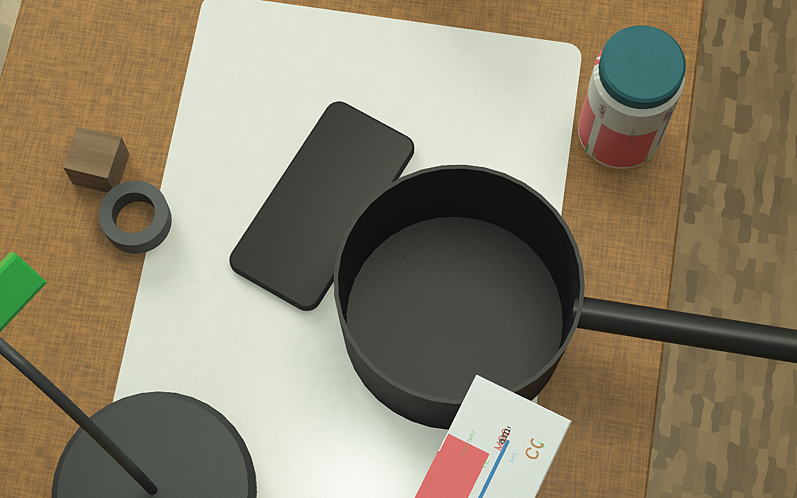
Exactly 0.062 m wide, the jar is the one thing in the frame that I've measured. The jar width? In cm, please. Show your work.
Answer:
Real span ≈ 6.2 cm (given)
So the width is 6.2 cm.
